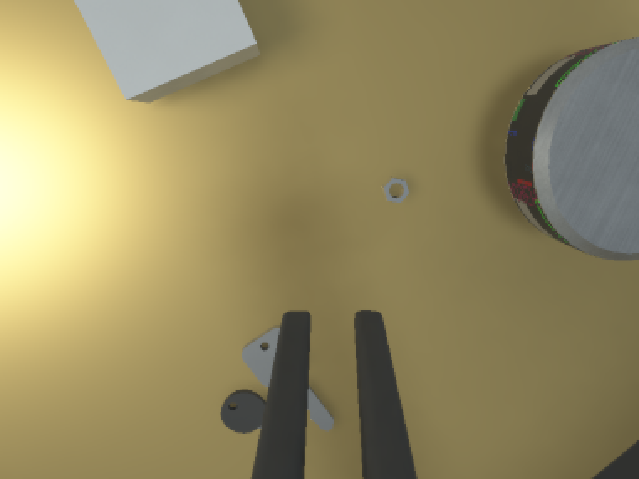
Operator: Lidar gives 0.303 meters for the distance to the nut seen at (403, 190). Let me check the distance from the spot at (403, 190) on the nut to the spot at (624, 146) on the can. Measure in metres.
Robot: 0.116 meters
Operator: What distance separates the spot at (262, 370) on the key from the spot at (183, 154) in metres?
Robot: 0.135 meters
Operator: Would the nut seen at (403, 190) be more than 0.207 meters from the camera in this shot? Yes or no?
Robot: yes
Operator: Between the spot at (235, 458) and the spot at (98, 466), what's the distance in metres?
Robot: 0.083 meters
